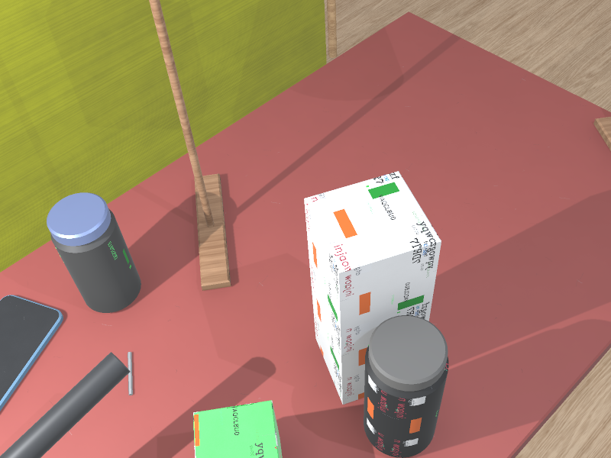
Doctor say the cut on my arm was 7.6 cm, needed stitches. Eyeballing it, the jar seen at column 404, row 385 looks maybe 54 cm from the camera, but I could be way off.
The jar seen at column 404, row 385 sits 49 cm from the camera.
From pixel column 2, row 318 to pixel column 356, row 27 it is 191 cm.
